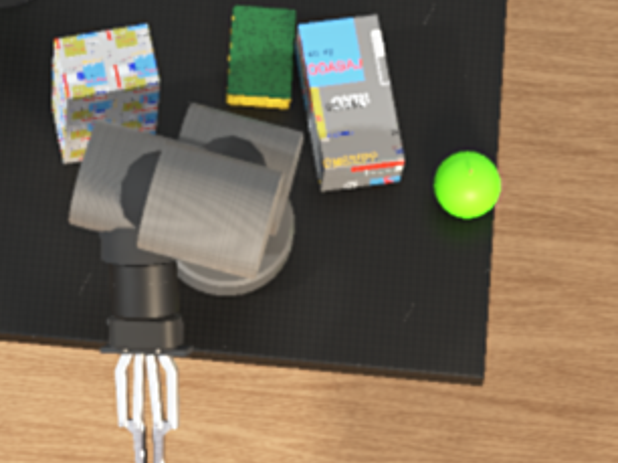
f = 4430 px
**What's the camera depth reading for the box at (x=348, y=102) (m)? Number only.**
4.56

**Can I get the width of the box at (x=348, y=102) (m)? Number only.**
0.09

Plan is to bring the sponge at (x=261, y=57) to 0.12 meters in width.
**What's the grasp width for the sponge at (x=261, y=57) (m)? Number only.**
0.06

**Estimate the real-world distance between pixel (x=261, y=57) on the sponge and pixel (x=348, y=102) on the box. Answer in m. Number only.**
0.11

